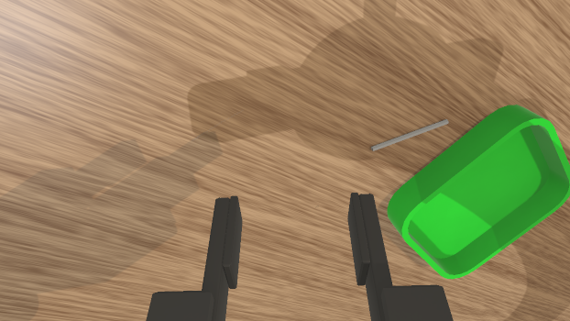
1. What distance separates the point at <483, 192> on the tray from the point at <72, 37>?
approx. 0.259 m
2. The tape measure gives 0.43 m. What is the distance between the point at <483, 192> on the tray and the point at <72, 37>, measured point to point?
0.43 m
